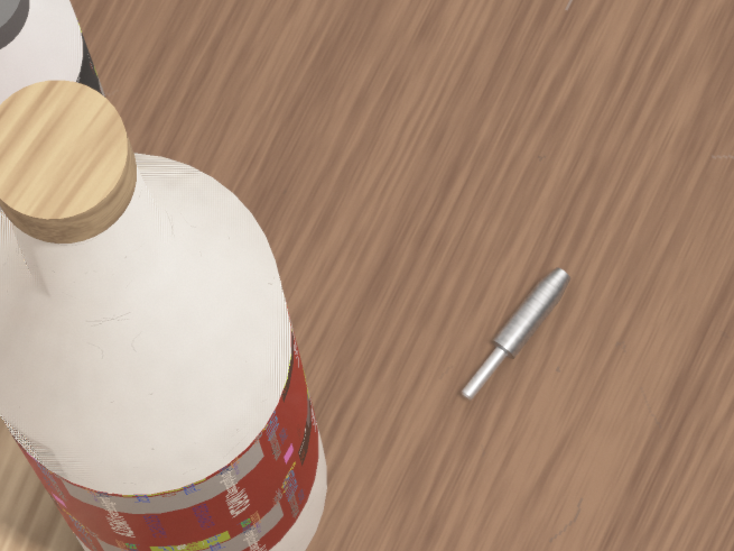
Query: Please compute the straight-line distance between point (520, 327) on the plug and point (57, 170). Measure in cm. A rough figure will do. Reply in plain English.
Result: It's about 31cm.
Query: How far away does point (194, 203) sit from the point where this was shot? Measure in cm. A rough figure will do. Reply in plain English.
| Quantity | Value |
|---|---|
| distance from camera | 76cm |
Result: No need to estimate: it's 76cm.
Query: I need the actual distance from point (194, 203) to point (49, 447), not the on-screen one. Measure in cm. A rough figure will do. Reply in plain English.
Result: 7cm
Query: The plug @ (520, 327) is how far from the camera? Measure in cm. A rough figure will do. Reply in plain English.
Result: The depth is 96cm.
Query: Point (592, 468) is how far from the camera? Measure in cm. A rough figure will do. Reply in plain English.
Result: That's 96cm.
